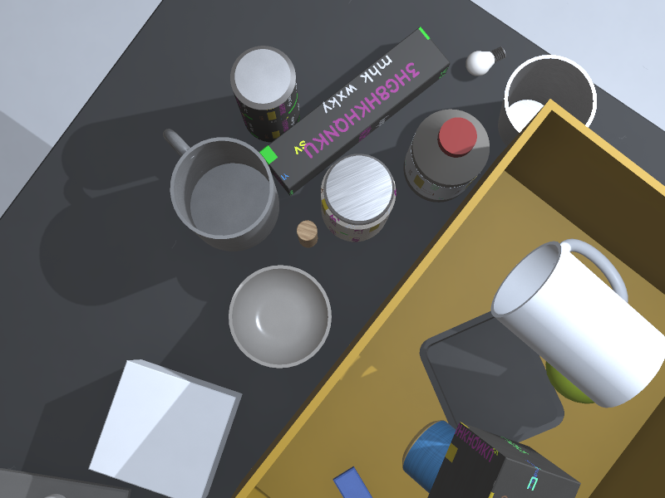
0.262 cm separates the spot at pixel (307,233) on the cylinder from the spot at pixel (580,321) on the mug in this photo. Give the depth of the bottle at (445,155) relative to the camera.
0.791 metres
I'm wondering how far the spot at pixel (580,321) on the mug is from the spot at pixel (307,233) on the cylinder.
I think there's been a mix-up: it looks like 0.262 metres, not 0.262 cm.
